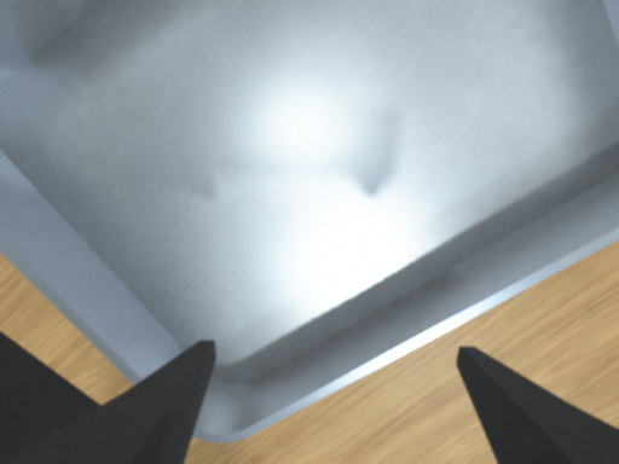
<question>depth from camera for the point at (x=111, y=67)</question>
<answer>139 mm</answer>
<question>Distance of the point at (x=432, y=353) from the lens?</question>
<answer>188 mm</answer>
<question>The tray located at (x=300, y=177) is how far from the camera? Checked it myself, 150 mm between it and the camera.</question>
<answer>150 mm</answer>
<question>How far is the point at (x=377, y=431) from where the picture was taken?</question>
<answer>199 mm</answer>
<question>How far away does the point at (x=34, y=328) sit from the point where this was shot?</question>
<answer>174 mm</answer>
